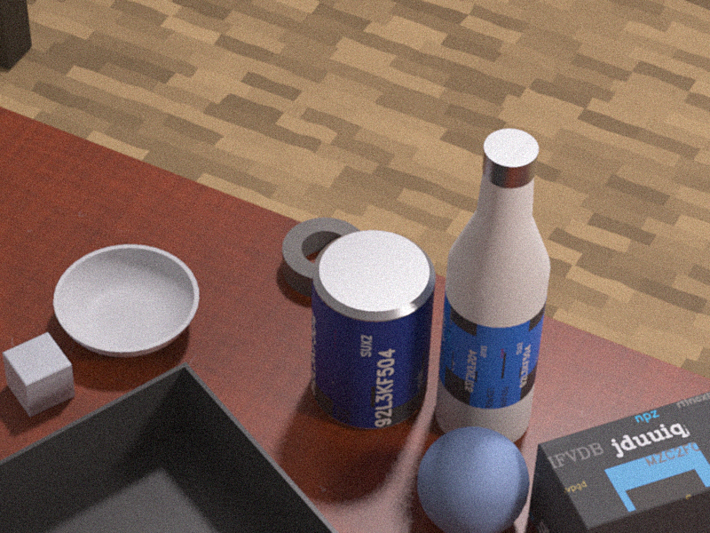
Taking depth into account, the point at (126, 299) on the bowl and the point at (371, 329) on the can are 0.21 m apart.
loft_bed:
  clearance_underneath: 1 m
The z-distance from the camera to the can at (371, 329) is 1.24 m.
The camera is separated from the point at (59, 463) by 1.24 m.
